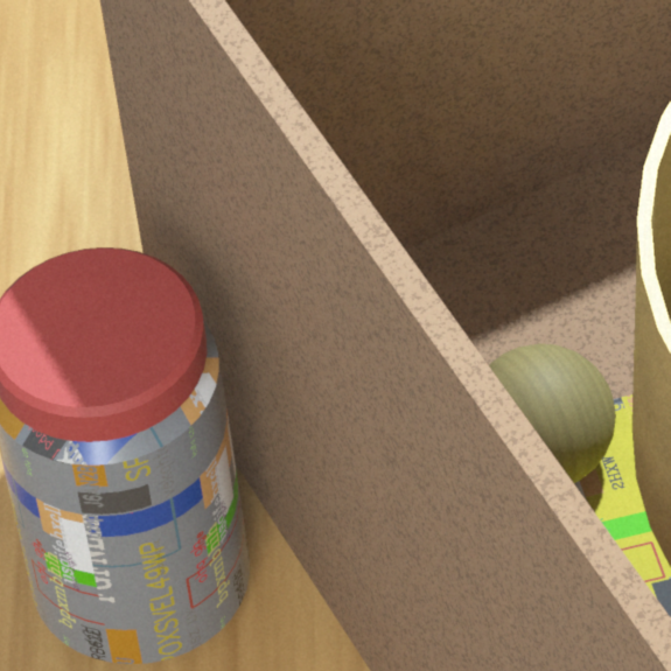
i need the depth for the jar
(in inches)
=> 43.5 in
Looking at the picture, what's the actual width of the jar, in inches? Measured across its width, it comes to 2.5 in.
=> 2.5 in
